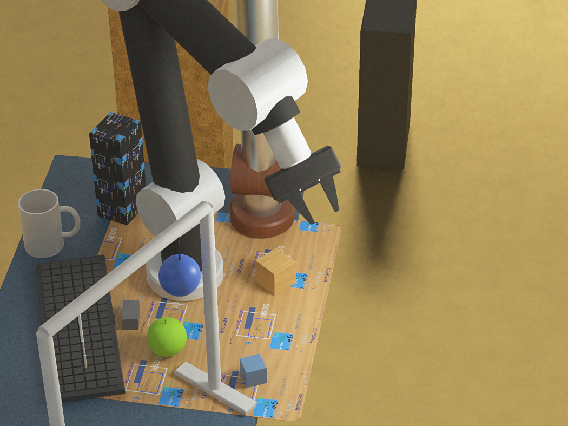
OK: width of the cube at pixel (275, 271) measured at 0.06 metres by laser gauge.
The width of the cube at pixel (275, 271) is 0.06 metres.
